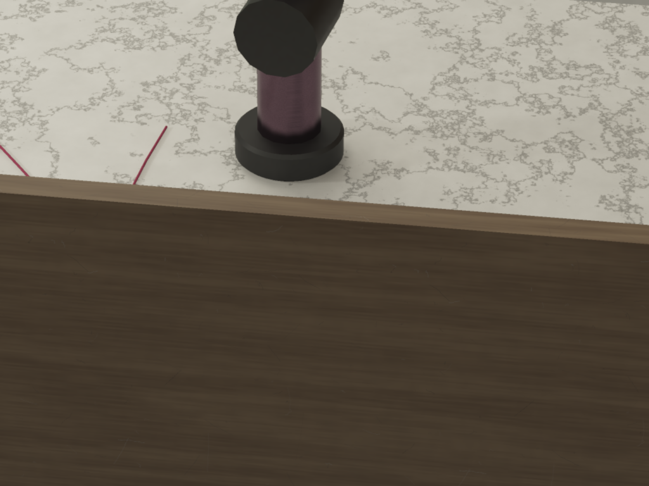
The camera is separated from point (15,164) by 2.31 m.
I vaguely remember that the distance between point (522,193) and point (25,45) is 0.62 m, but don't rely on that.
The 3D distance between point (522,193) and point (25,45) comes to 0.66 m.
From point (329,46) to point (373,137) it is 0.21 m.
